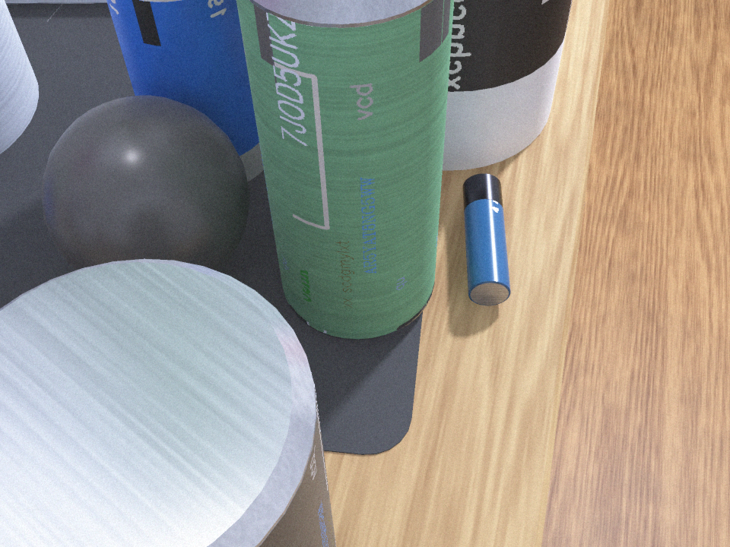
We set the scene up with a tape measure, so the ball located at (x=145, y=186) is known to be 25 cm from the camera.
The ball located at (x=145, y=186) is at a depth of 25 cm.
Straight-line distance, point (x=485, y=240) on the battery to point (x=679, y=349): 95.3 cm.
